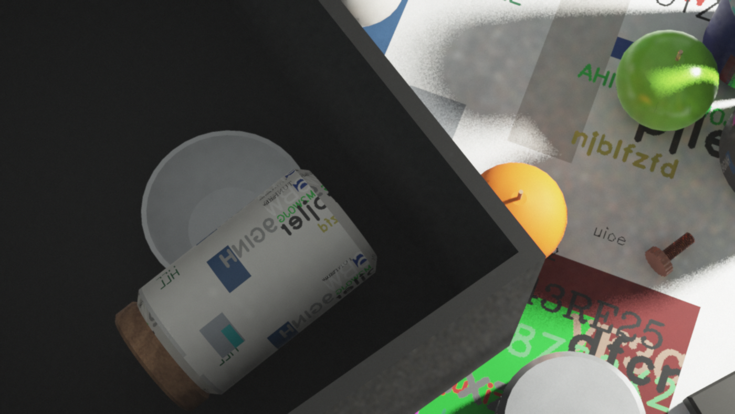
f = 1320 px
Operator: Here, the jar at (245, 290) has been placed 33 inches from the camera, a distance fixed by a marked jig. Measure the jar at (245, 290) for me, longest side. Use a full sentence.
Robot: The true length of the jar at (245, 290), not its pixel size, is 6.4 inches.
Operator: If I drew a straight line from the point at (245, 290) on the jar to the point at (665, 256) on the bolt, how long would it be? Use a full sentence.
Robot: Going straight from the point at (245, 290) on the jar to the point at (665, 256) on the bolt covers 12.7 inches.
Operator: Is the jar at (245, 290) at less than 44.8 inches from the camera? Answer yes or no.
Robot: Yes.
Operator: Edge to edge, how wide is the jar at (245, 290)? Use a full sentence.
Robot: In reality, the jar at (245, 290) is 3.4 inches wide.
